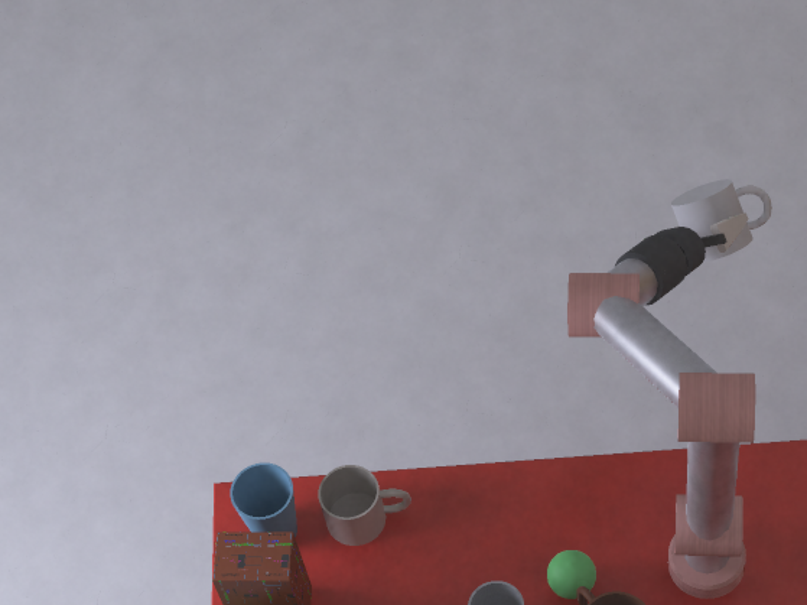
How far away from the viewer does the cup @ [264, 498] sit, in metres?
2.63 meters
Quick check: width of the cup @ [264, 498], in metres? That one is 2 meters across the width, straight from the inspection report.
Roughly 0.08 meters. The 2 meters figure must have the wrong number or unit.
